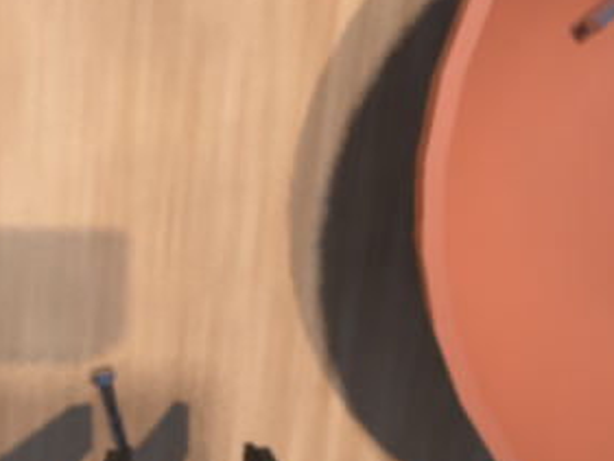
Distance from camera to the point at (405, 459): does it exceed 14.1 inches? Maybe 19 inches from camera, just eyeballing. No.
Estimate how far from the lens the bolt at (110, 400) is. Around 4.7 inches.
